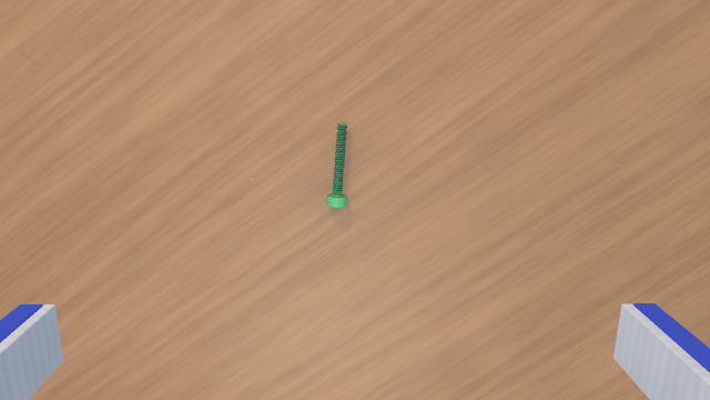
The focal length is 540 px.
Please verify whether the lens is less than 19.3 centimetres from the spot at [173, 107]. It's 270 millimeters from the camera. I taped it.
no
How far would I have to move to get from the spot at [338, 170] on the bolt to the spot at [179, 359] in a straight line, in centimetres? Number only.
14.1
